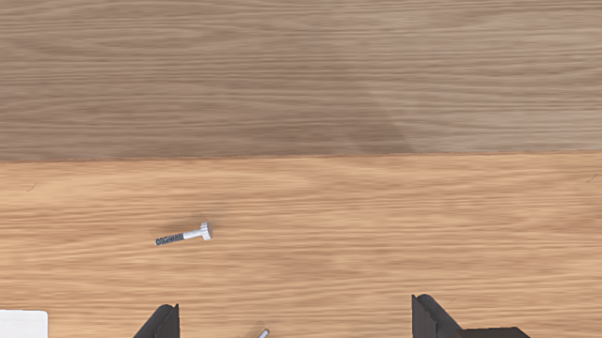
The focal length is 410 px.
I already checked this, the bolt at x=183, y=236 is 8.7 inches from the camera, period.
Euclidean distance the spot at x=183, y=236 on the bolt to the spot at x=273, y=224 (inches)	1.9
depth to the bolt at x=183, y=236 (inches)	8.7
